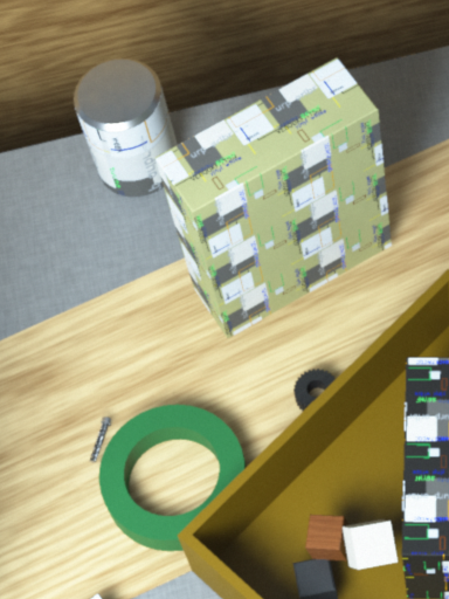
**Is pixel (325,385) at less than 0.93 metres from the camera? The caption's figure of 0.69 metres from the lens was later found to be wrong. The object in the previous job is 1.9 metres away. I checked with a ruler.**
nope

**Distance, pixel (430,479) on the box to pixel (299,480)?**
0.15 metres

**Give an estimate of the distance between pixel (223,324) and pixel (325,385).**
0.1 metres

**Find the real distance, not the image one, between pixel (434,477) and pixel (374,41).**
0.76 metres

